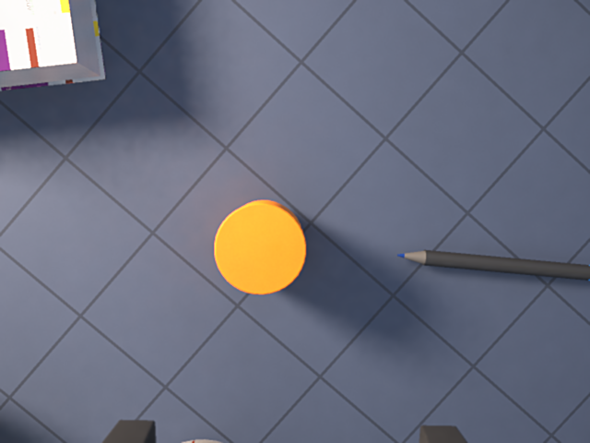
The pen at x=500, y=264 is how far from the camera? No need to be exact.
The camera is separated from the pen at x=500, y=264 by 0.25 m.
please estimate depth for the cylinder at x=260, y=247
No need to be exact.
The camera is separated from the cylinder at x=260, y=247 by 0.22 m.
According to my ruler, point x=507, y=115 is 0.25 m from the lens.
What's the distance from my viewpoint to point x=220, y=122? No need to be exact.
In camera coordinates, point x=220, y=122 has a depth of 0.25 m.
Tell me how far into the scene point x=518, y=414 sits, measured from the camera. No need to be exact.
The camera is separated from point x=518, y=414 by 0.26 m.
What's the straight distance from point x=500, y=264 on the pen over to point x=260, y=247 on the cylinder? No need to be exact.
Measured point to point, point x=500, y=264 on the pen and point x=260, y=247 on the cylinder are 0.12 m apart.
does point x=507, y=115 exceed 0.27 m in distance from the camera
no
